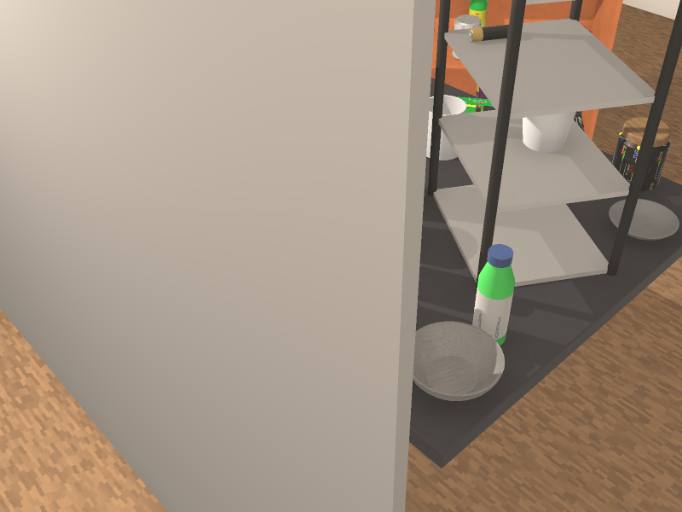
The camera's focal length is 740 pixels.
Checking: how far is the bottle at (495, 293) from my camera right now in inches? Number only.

36

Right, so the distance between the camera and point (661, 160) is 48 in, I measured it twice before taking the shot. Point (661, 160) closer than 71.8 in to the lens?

Yep.

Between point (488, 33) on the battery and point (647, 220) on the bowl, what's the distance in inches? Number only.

16.2

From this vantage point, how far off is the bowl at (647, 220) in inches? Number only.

46.9

